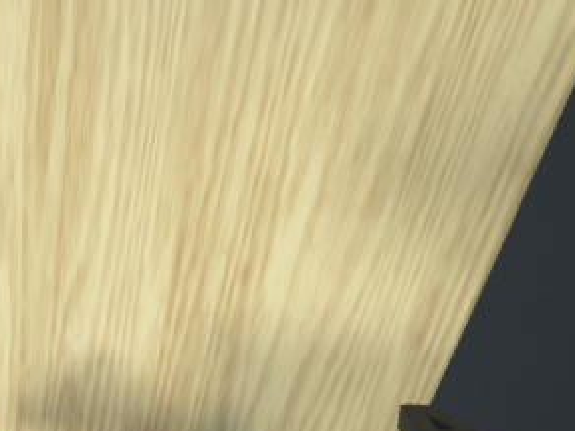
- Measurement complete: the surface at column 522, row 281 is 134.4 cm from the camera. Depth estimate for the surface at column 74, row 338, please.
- 19.8 cm
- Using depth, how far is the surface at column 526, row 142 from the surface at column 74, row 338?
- 16.4 cm
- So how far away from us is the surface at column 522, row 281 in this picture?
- 134.4 cm
